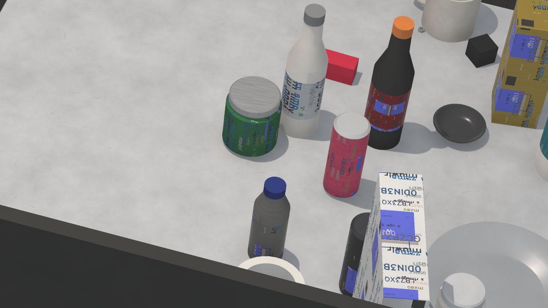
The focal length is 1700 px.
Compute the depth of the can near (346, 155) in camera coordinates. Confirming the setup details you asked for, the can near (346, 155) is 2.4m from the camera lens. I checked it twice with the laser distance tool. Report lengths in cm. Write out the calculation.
Depth: about 240.0 cm (from the question)
Answer: 240.0 cm
